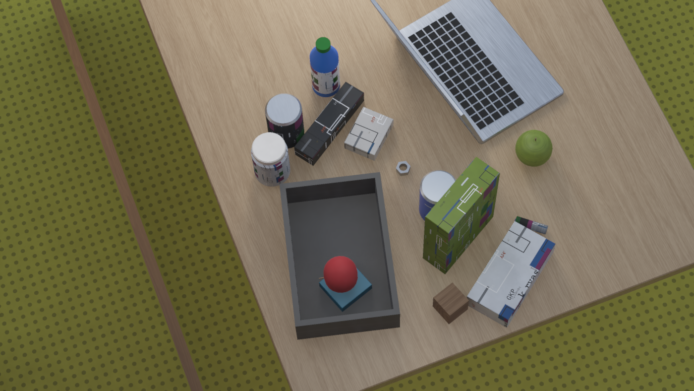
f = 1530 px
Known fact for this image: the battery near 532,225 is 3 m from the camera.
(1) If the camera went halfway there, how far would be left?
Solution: 1.5 m.
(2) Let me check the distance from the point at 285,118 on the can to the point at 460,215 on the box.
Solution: 0.43 m.
